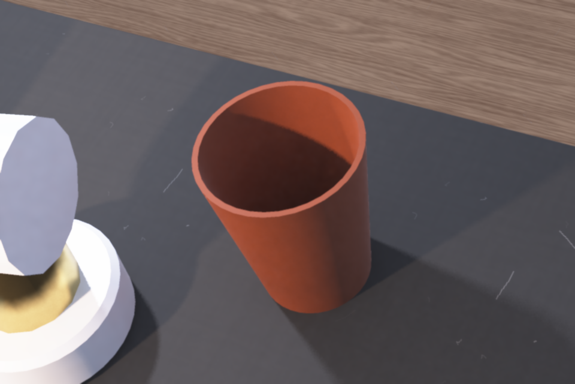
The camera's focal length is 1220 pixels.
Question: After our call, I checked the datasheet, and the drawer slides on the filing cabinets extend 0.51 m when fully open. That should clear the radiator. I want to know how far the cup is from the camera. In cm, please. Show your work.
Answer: Actual size ≈ 8.0 cm
Edge pixels: (207, 201), (368, 194)
Size in the image = √((368 - 207)² + (201 - 194)²) = 161 px
Depth = focal length · actual size / size in the image = 1220 · 8.0 / 161 = 60.6 cm
